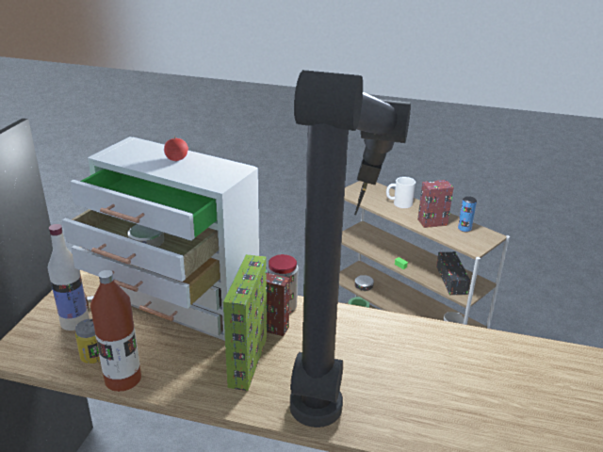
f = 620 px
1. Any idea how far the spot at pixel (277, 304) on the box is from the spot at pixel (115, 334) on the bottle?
About 42 cm.
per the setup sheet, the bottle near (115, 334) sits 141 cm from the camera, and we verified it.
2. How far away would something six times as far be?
846 cm.
